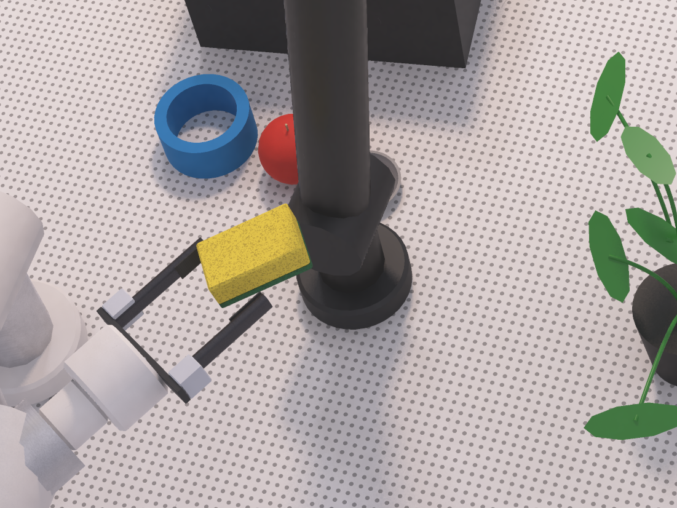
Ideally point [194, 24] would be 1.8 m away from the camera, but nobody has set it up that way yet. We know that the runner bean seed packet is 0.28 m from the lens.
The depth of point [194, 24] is 2.2 m.
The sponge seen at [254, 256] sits 1.74 m from the camera.
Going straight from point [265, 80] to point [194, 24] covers 0.1 m.
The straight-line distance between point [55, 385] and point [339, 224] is 0.35 m.
